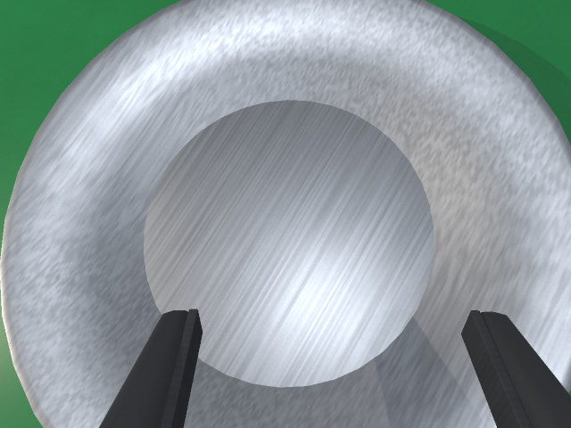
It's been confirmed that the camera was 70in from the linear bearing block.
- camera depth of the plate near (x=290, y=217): 6in
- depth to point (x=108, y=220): 6in
